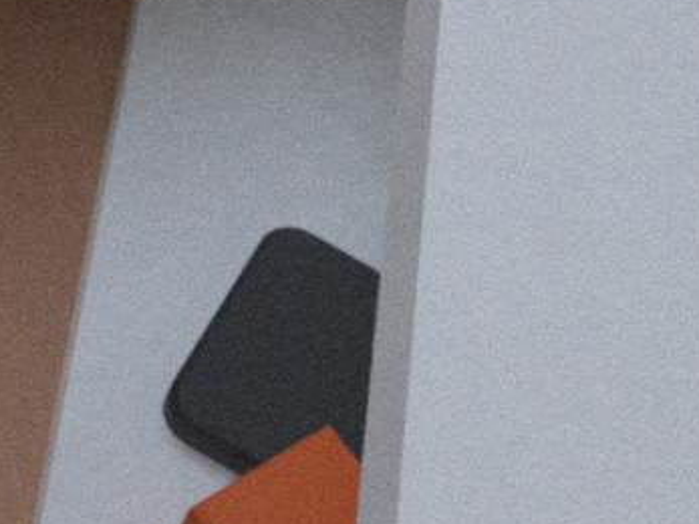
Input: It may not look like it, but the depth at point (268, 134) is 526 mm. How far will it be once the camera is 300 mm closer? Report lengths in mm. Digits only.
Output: 226
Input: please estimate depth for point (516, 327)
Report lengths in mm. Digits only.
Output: 214
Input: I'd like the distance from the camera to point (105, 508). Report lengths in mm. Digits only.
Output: 460
